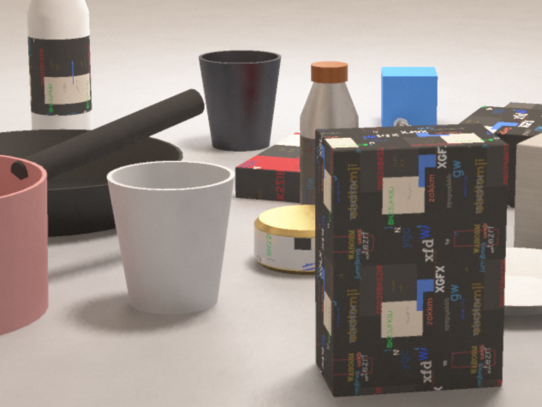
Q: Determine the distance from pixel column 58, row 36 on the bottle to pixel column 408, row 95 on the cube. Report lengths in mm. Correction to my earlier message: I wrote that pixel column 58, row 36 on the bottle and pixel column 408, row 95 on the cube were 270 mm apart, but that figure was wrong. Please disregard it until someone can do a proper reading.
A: 376
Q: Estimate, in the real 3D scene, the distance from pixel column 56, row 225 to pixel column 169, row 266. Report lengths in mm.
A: 234
